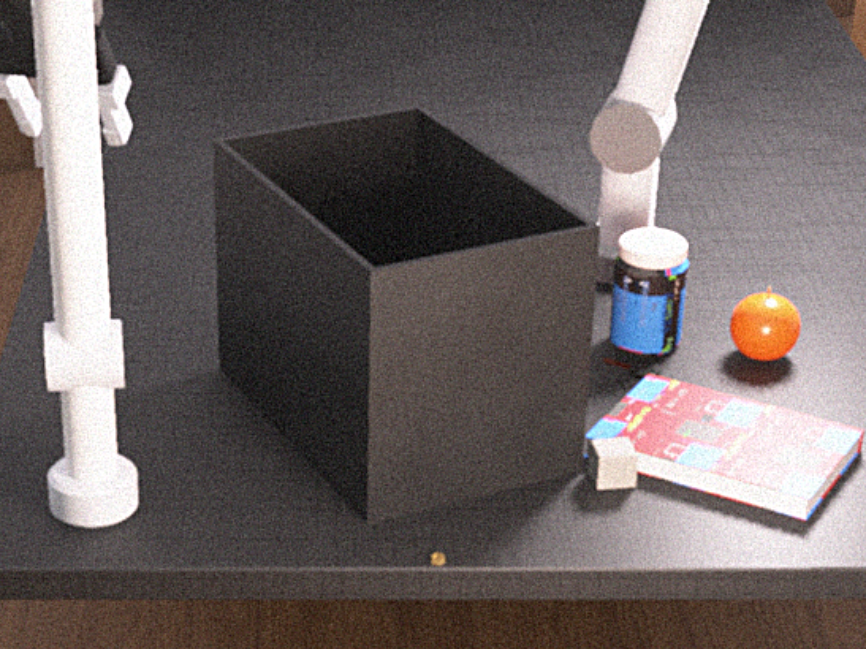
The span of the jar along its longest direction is 0.4 feet.
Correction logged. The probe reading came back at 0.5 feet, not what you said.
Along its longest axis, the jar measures 0.5 feet.
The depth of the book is 7.4 feet.
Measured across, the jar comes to 0.3 feet.
